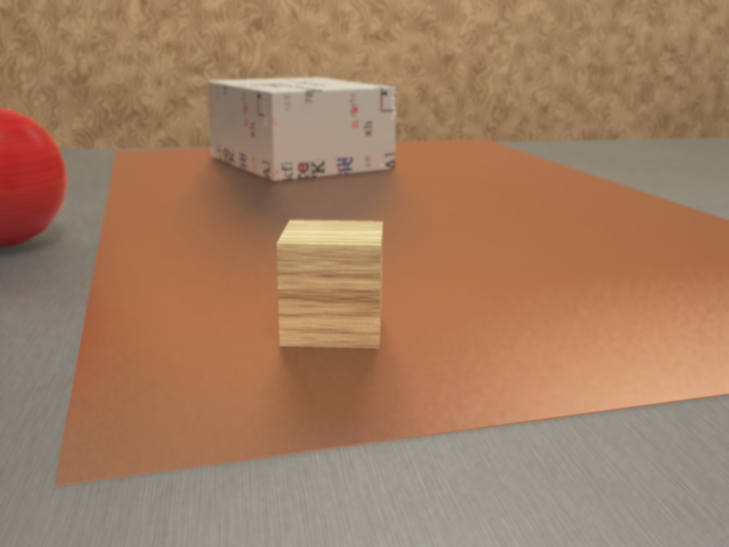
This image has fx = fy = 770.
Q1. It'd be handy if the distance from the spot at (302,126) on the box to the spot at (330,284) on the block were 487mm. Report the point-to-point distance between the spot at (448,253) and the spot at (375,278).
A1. Around 112mm

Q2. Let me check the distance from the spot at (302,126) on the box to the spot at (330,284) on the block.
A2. Around 276mm

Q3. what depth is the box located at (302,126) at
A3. Around 490mm

